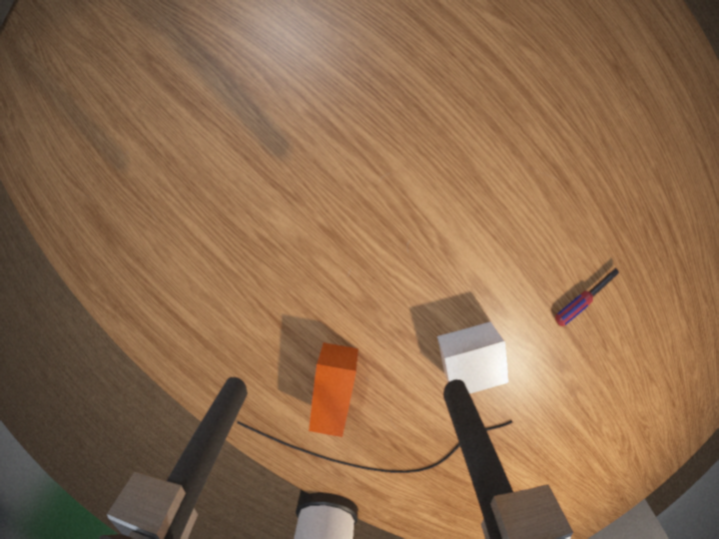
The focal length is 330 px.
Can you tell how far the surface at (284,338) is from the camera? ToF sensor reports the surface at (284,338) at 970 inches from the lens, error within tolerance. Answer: It looks closer to 11.9 inches, so I'd double-check that 970 inches.
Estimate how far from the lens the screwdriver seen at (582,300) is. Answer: roughly 10.3 inches
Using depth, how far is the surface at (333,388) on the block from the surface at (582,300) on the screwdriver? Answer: roughly 9.8 inches
